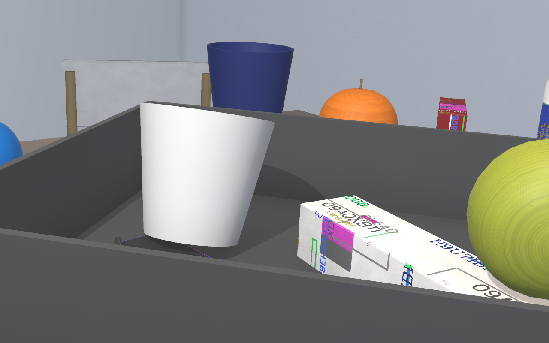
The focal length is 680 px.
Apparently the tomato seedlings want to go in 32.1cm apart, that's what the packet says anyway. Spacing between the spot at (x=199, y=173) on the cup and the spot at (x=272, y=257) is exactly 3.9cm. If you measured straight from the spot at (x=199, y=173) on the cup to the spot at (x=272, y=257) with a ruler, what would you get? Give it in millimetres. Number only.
39
